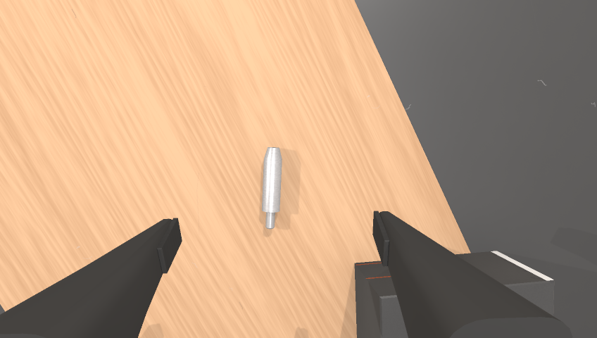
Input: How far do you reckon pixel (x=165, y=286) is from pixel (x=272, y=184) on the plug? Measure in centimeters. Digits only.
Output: 9.2
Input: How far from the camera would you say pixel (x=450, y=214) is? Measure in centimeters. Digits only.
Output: 25.7
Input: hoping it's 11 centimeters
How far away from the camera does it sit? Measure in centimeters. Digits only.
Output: 25.7
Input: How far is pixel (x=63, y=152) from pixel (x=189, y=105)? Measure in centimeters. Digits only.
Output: 7.7
